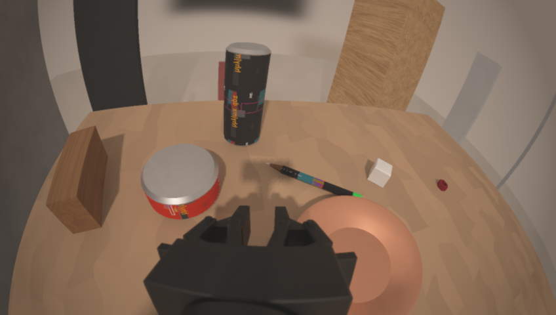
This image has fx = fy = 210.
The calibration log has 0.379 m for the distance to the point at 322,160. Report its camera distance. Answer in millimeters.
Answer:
379 mm
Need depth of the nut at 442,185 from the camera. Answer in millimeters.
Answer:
364 mm
